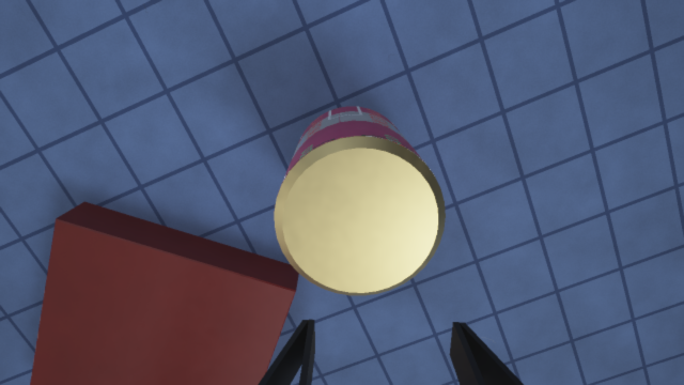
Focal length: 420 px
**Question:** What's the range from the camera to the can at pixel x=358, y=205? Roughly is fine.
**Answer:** Looks like 18 cm.

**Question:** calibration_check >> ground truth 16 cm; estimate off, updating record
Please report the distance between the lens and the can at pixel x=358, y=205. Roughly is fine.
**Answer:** 16 cm.

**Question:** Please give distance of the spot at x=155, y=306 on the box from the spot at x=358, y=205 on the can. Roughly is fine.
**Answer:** 16 cm

